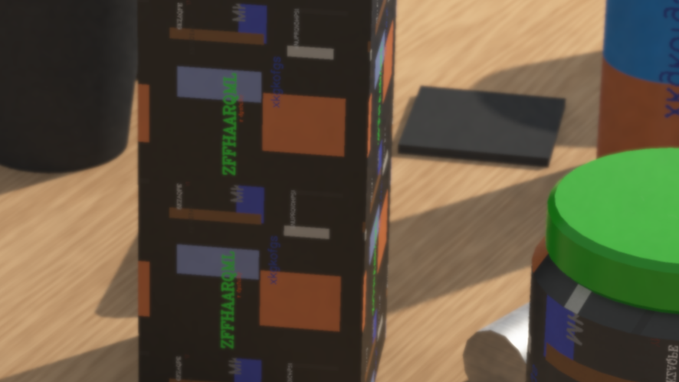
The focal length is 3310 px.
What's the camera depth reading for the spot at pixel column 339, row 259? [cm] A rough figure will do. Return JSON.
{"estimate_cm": 101}
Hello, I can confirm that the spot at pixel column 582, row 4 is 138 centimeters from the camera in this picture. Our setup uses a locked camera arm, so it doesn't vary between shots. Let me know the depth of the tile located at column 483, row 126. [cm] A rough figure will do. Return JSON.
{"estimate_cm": 125}
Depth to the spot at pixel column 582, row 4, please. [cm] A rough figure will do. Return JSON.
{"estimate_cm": 138}
